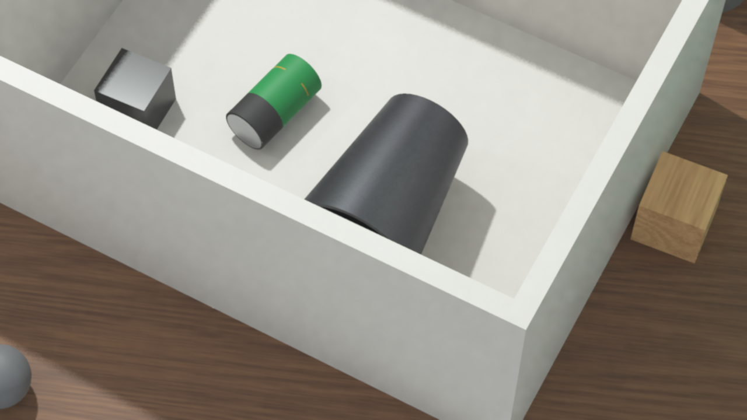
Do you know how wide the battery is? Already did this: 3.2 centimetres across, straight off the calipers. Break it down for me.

Real size ≈ 3.2 cm (given)
There's nothing to calculate: the width is 3.2 cm.
